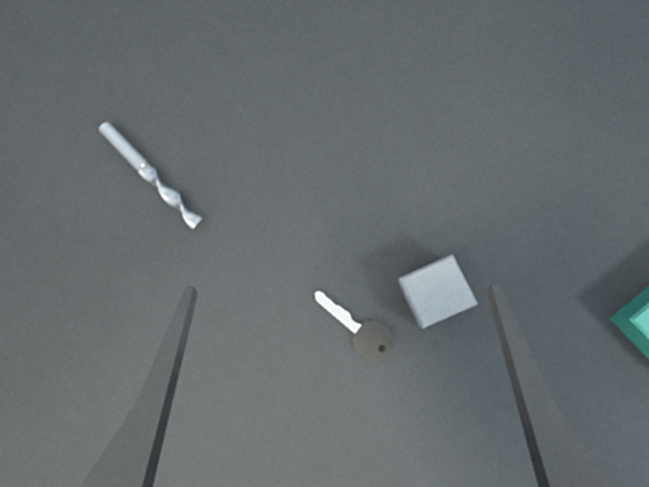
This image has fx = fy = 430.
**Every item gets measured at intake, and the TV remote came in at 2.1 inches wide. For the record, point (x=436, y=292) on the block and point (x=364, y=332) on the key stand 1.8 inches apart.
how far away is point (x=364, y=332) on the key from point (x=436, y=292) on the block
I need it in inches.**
1.8

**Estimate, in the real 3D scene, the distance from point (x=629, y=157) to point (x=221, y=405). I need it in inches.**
10.1

